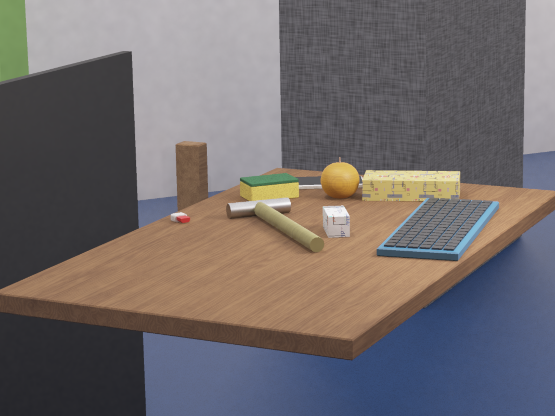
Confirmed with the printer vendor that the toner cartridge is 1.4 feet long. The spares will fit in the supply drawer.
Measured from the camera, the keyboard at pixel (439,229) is 9 feet away.
